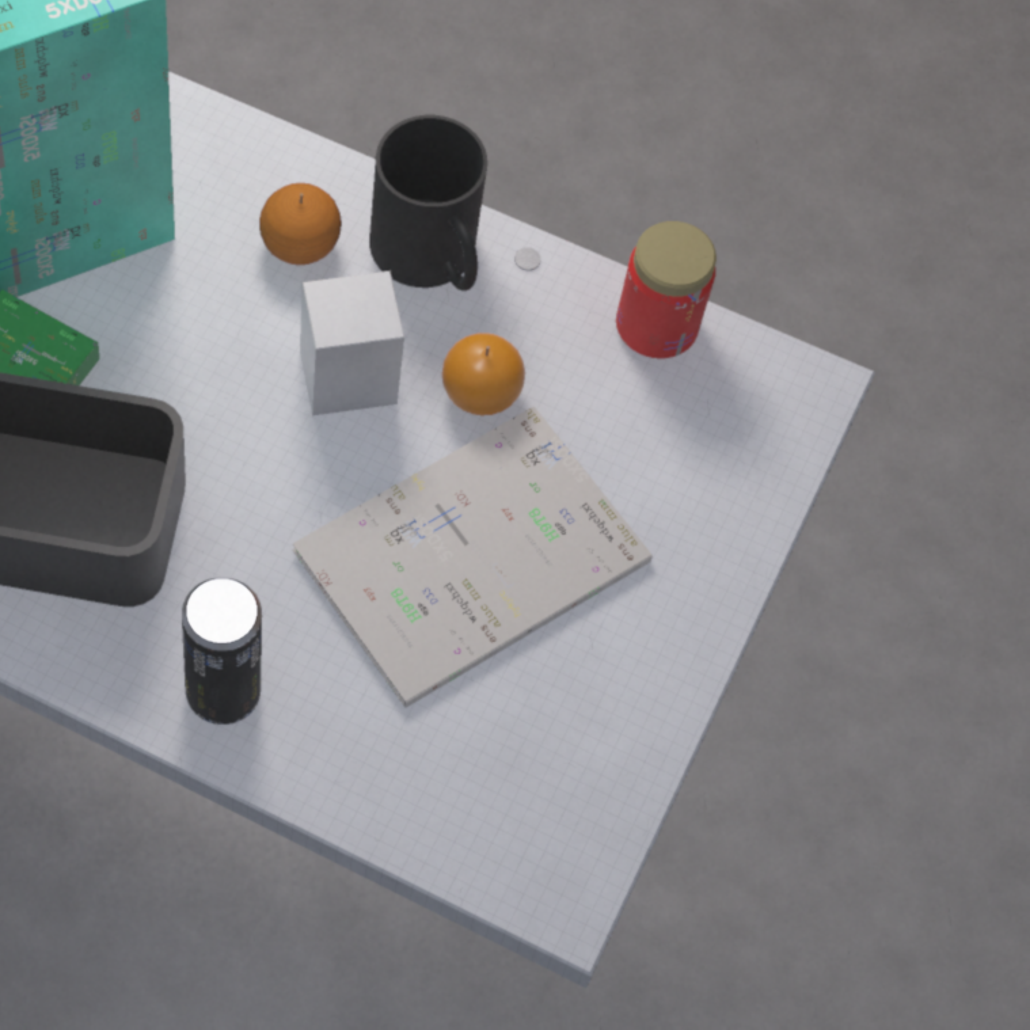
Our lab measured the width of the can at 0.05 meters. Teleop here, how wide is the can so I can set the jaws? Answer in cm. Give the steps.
True size ≈ 5.0 cm (given)
So the width is 5.0 cm.
